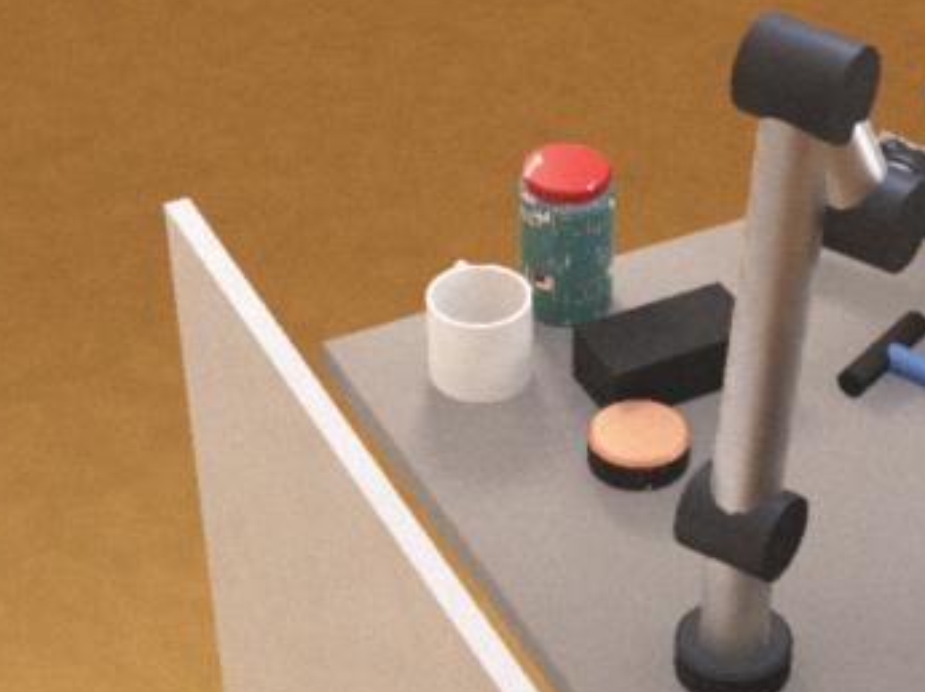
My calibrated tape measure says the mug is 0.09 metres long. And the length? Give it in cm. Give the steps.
Physical size = 9.0 cm (from the question)
No estimate is needed, so the answer is 9.0 cm.
